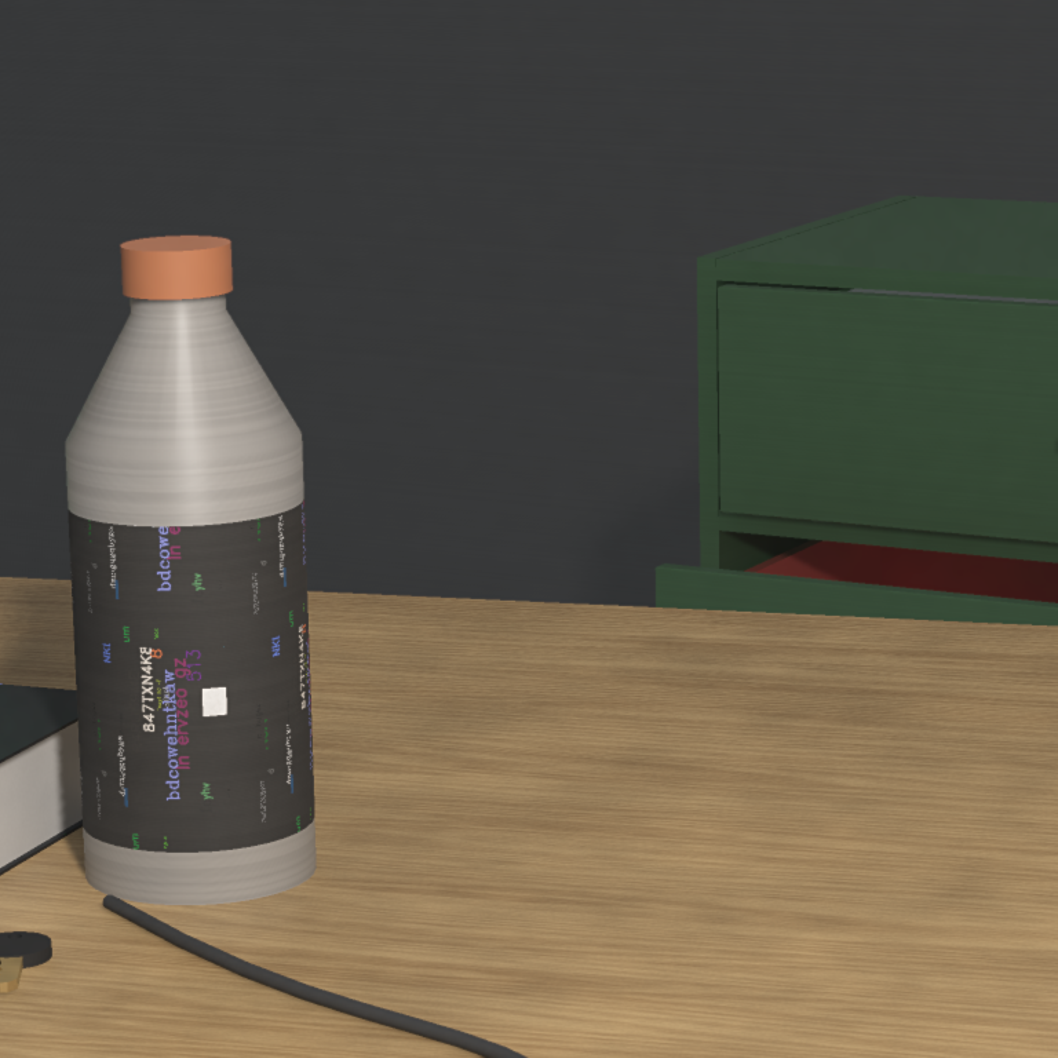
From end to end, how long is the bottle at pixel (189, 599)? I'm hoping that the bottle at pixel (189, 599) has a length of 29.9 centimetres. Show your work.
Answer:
Depth ≈ 106.6 cm
Endpoints: (174, 236), (202, 905)
Size in pixels = sqrt((202 - 174)^2 + (905 - 236)^2) = 670 px
Focal length ≈ 3920 px
Real size = depth * size in pixels / focal length = 106.6 * 670 / 3920 = 18.2 cm
